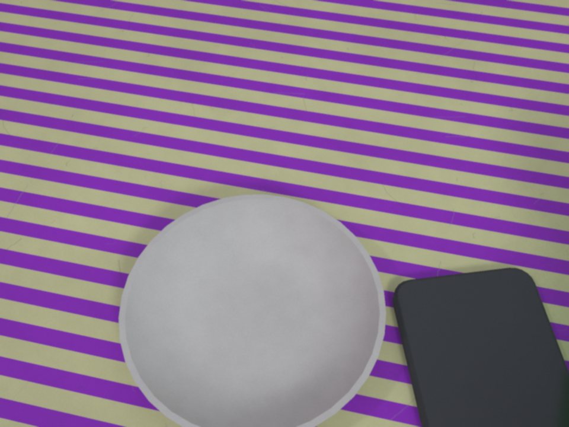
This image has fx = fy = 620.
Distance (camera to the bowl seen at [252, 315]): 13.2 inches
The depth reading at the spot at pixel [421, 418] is 12 inches.
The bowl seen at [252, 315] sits 13.2 inches from the camera.
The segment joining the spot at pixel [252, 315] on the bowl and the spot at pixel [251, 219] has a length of 2.2 inches.
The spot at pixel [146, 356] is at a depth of 12.2 inches.
